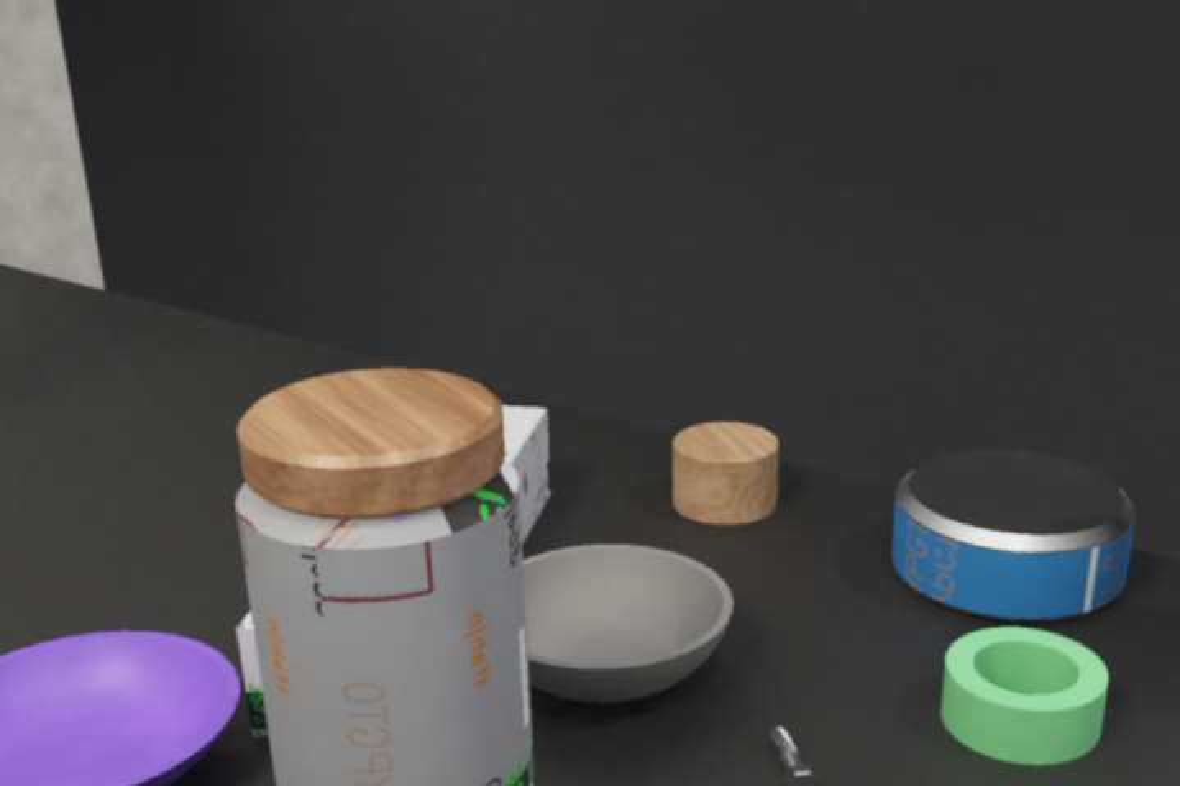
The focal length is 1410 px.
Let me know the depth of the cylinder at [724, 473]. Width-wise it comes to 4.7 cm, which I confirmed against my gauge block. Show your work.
Real size ≈ 4.7 cm (your figure)
Edge pixels: (673, 473), (777, 473)
Size in pixels = 777 - 673 = 104 px
Distance = focal length · real size / size in pixels = 1410 · 4.7 / 104 = 63.7 cm
